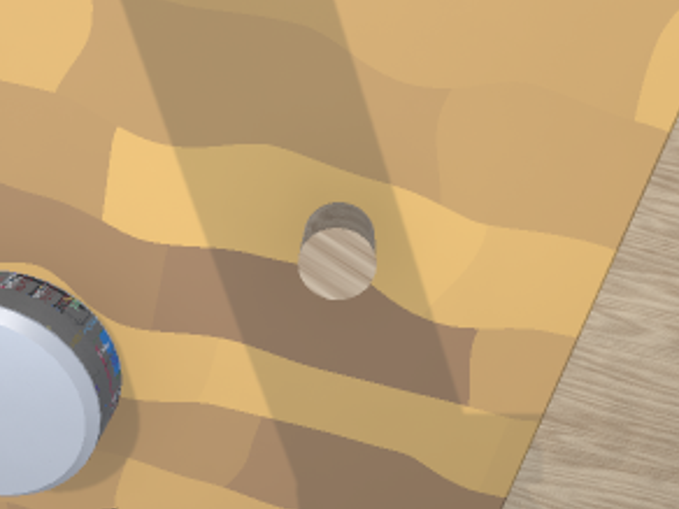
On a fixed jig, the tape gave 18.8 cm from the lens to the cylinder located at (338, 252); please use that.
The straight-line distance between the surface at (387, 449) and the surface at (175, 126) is 12.4 cm.
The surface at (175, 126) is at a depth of 19.9 cm.
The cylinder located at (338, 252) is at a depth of 18.8 cm.
